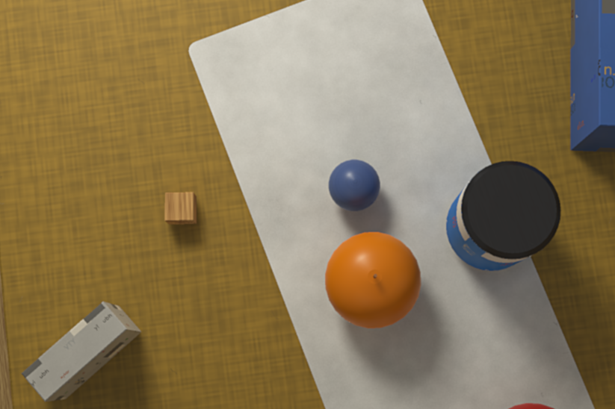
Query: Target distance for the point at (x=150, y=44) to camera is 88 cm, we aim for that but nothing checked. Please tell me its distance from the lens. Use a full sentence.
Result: Seen from the camera, the point at (x=150, y=44) lies at a depth of 94.8 cm.
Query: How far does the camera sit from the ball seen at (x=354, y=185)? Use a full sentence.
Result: The camera sees the ball seen at (x=354, y=185) at a depth of 88.4 cm.
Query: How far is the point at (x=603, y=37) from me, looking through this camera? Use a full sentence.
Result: Measured from the camera, the point at (x=603, y=37) is 84.2 cm away.
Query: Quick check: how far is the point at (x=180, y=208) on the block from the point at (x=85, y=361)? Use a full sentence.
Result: In the real scene, the point at (x=180, y=208) on the block and the point at (x=85, y=361) are separated by 14.7 cm, point to point.
